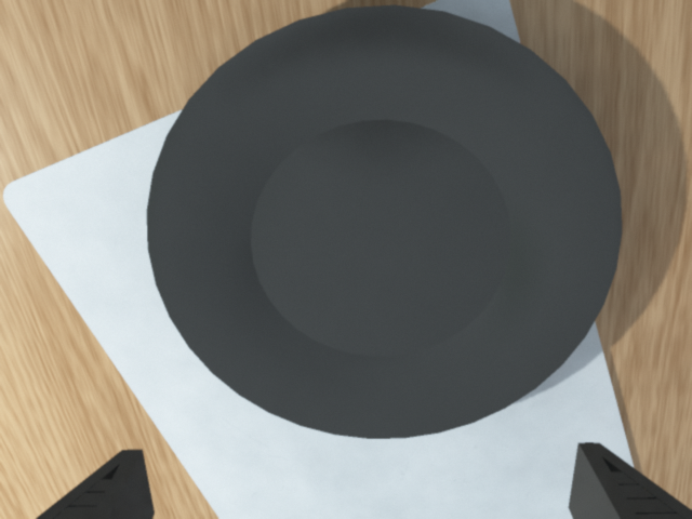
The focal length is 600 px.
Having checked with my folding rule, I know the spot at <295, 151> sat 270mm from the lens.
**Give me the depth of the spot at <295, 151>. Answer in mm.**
270 mm

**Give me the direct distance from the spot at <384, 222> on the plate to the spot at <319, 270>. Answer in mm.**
41 mm

